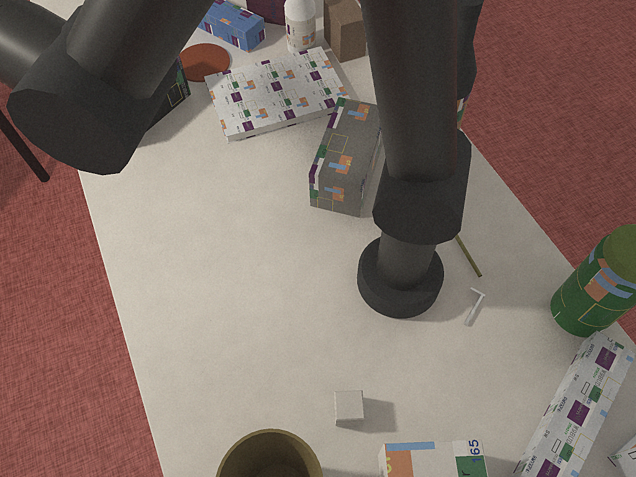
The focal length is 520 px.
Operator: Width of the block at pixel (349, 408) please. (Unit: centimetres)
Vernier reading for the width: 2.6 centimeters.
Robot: 2.6 centimeters
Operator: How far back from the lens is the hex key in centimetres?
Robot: about 54.9 centimeters
